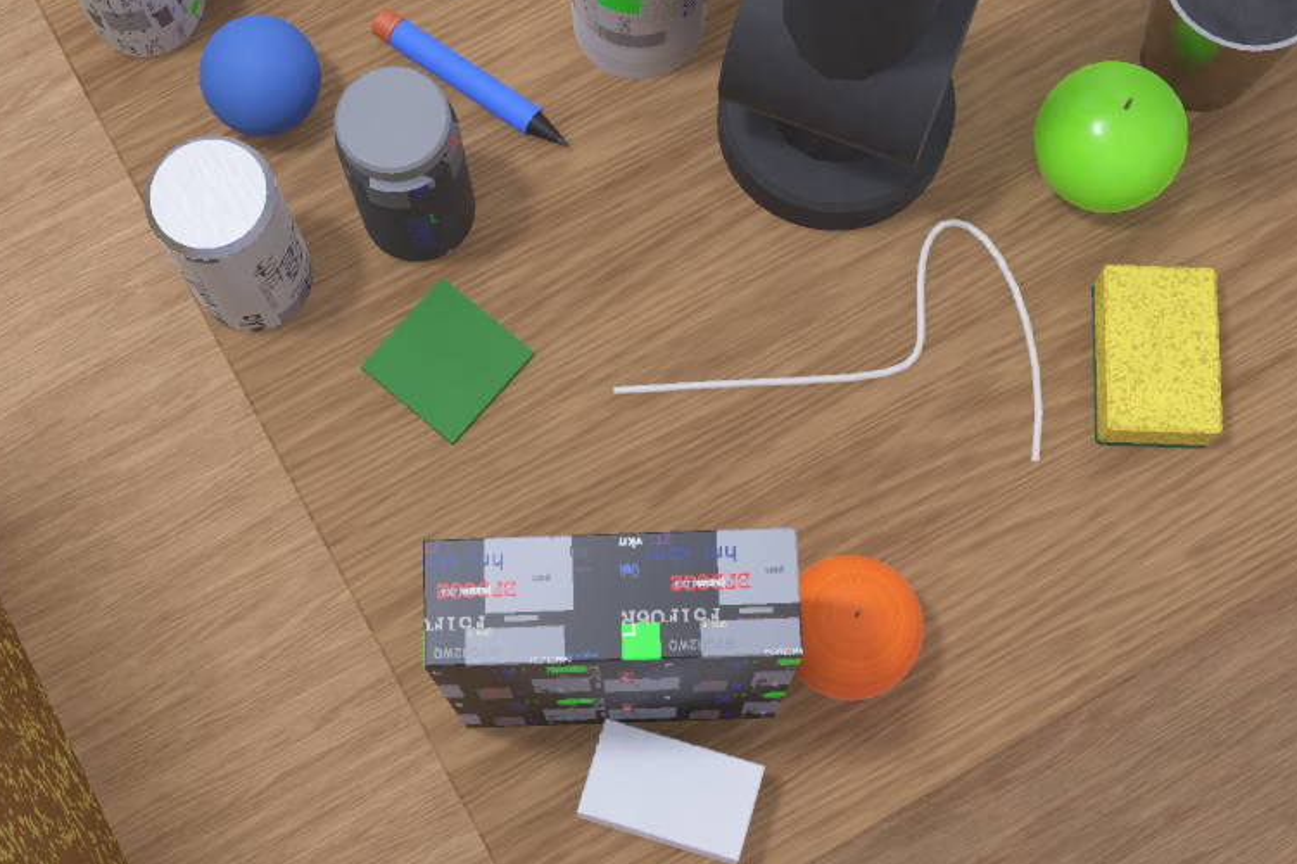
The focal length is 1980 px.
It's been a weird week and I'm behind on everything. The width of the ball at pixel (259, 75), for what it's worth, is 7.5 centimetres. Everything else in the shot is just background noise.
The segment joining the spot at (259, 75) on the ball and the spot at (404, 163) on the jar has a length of 15.5 centimetres.
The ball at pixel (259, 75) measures 7.5 centimetres across.
